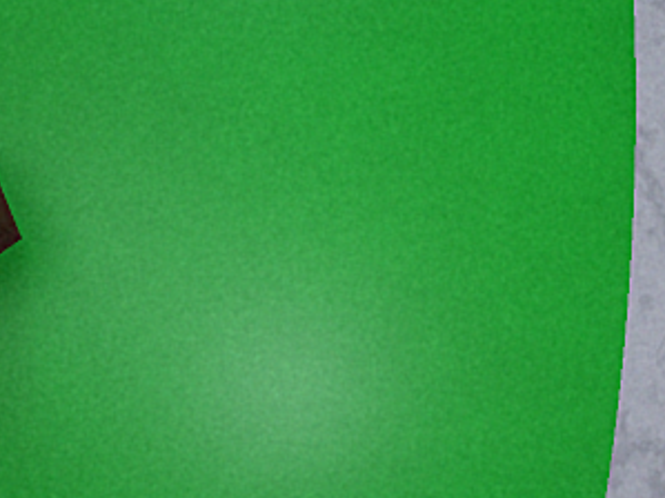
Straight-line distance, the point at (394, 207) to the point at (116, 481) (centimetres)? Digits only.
9.7
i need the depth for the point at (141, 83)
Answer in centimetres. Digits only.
17.5
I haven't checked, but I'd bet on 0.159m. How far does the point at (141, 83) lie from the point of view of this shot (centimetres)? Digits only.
17.5
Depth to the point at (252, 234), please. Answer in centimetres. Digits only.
16.1
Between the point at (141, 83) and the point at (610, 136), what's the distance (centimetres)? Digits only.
13.1
